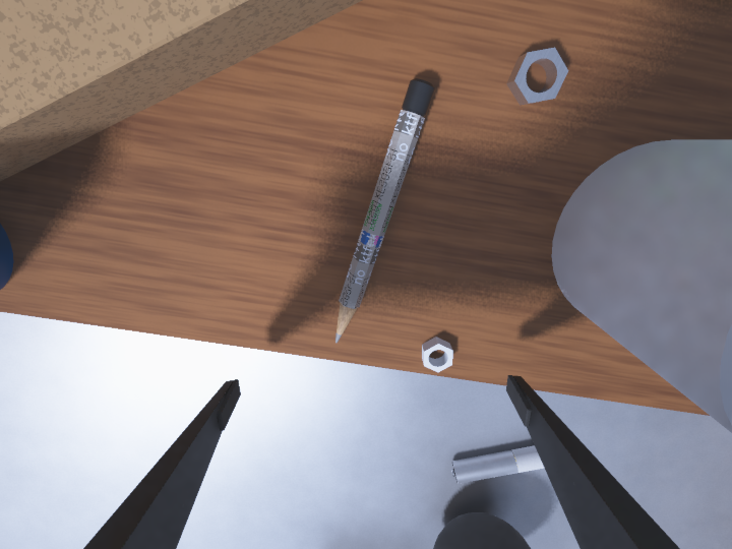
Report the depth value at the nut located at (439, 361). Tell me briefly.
Relative to the camera, the nut located at (439, 361) sits at a depth of 176 mm.
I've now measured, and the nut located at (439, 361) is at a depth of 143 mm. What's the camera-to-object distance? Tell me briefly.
The nut located at (439, 361) is at a depth of 143 mm.
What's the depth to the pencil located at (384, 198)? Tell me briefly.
Measured from the camera, the pencil located at (384, 198) is 119 mm away.
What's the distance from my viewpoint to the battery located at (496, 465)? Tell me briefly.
The battery located at (496, 465) is at a depth of 153 mm.
